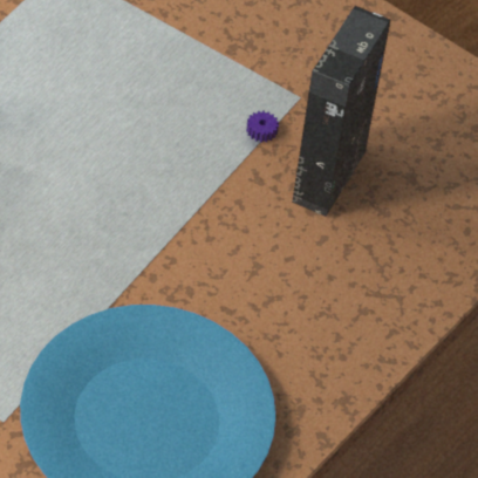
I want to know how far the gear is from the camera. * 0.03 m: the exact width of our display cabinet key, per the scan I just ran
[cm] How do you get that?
Real size ≈ 3.0 cm
Edges: (246, 126), (278, 126)
Size in pixels = 278 - 246 = 32 px
Focal length ≈ 2010 px
Depth = focal length × real size / size in pixels = 2010 × 3.0 / 32 = 188.4 cm
